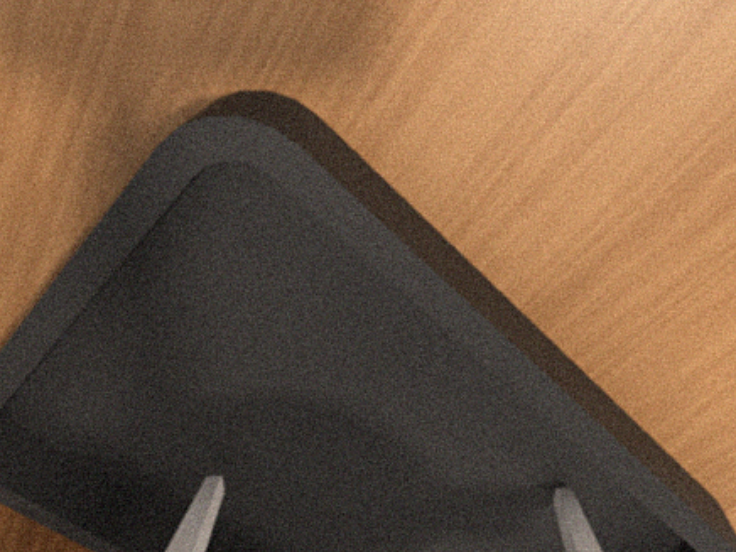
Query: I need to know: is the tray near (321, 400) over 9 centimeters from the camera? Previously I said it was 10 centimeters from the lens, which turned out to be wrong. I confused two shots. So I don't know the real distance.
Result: Yes
